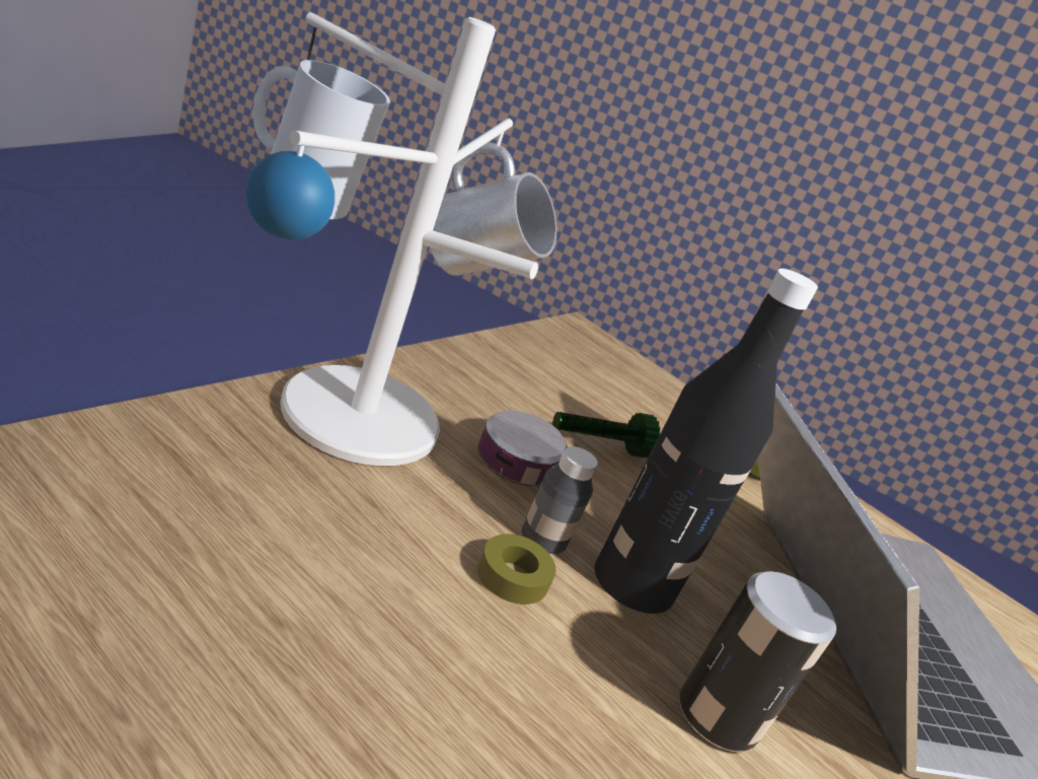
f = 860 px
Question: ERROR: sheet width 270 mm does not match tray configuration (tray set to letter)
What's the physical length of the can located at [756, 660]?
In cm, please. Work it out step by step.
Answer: Distance from the camera: about 61.7 cm
Edge pixels: (704, 738), (806, 585)
Size in the image = sqrt((806 - 704)^2 + (738 - 585)^2) = 184 px
Physical size = distance from the camera * size in the image / focal length = 61.7 * 184 / 860 = 13.2 cm
